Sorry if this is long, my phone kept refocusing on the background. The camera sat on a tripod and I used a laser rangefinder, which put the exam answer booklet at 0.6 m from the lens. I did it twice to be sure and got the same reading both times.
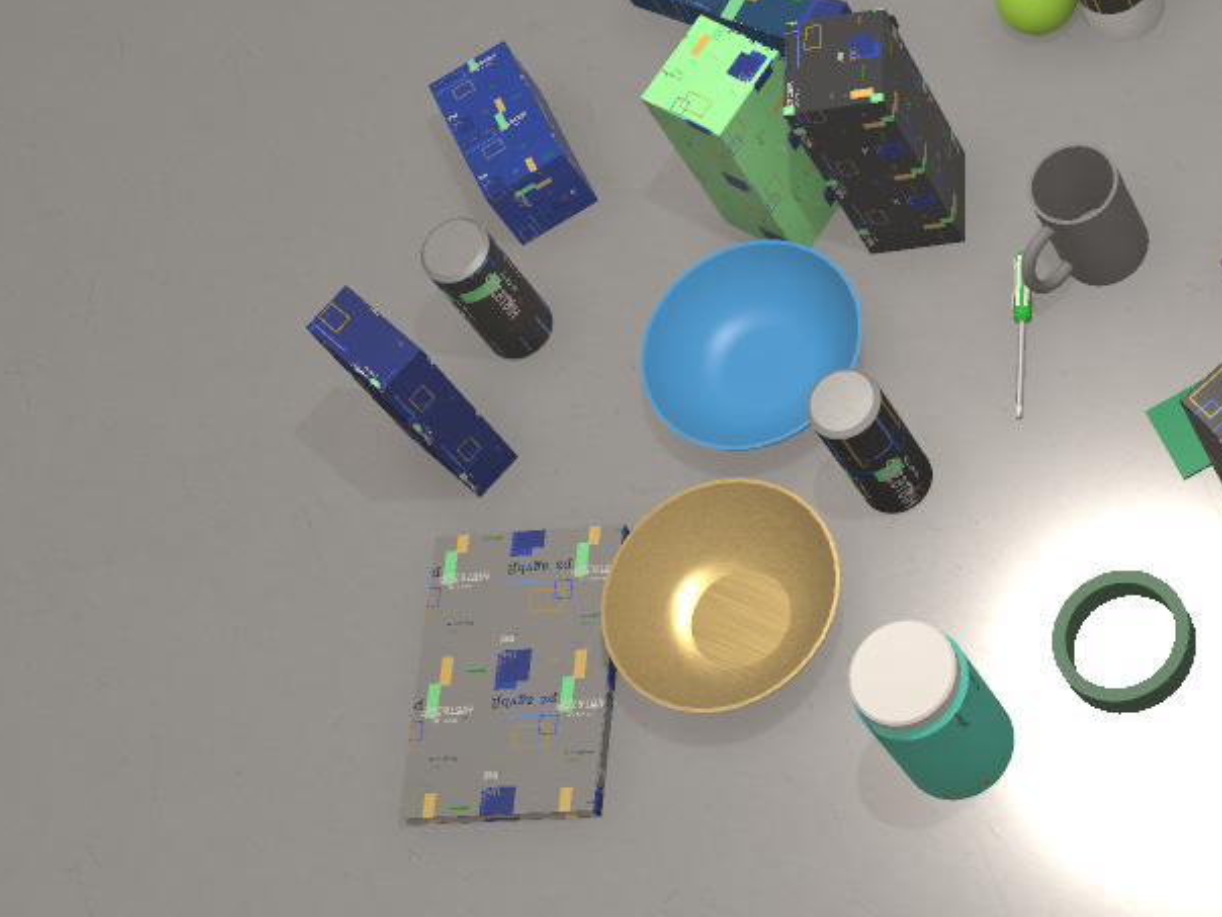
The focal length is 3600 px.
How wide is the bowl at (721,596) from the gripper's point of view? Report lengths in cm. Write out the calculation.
Depth ≈ 251.4 cm
Edge pixels: (603, 595), (836, 595)
Apparent span = 836 − 603 = 233 px
Real span = depth × apparent span ÷ focal length = 251.4 × 233 ÷ 3600 = 16.3 cm
